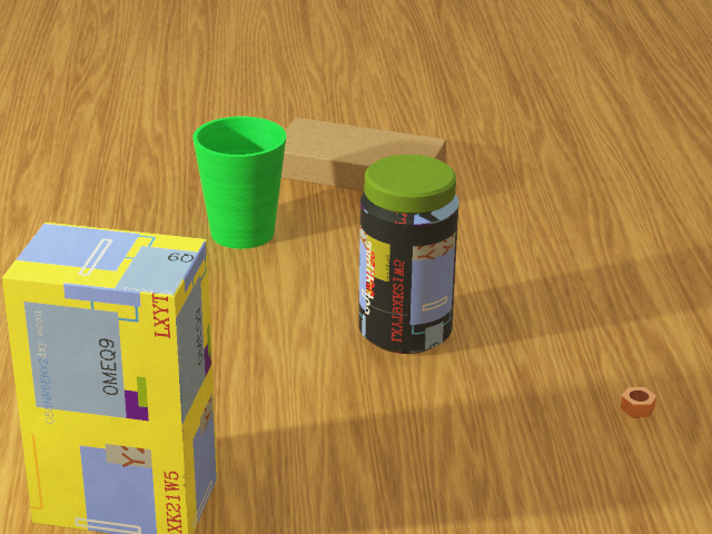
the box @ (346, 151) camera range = 1.232 metres
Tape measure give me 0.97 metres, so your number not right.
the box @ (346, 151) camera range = 0.97 metres
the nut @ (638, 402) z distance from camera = 0.754 metres
